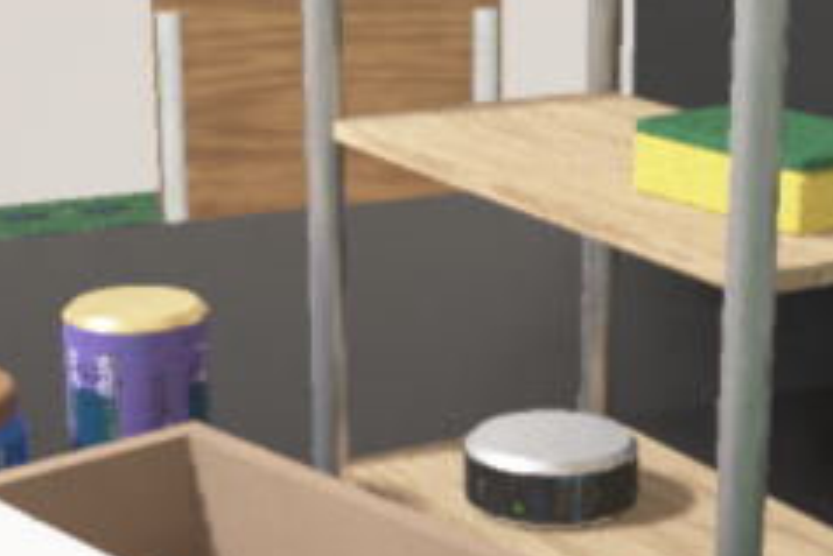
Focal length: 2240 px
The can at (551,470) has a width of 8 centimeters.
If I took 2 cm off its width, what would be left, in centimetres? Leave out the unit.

6

